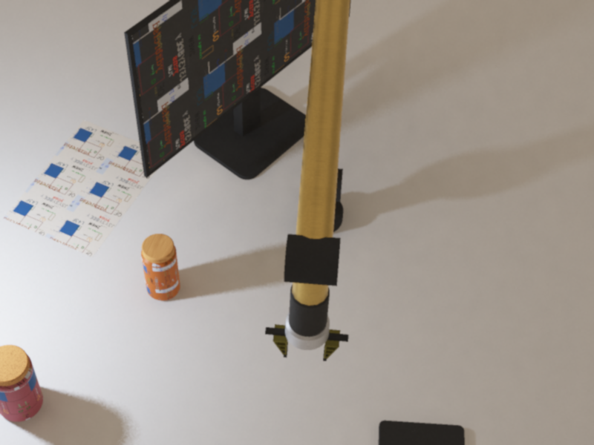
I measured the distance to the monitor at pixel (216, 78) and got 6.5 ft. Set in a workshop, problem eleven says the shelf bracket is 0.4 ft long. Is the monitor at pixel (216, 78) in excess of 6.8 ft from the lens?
No.

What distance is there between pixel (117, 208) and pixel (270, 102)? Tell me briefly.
A string stretched from pixel (117, 208) to pixel (270, 102) would measure 1.2 ft.

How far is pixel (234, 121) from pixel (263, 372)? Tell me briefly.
As the crow flies, pixel (234, 121) to pixel (263, 372) is 1.7 ft.

